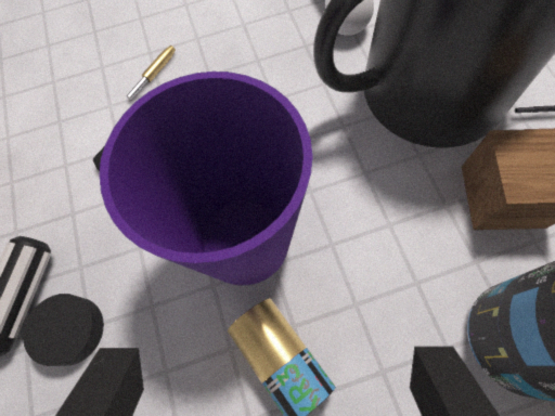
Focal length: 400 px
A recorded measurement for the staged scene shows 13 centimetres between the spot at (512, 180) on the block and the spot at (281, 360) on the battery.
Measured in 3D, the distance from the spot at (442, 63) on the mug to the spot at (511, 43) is 2.6 centimetres.
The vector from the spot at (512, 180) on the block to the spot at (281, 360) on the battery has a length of 13 centimetres.
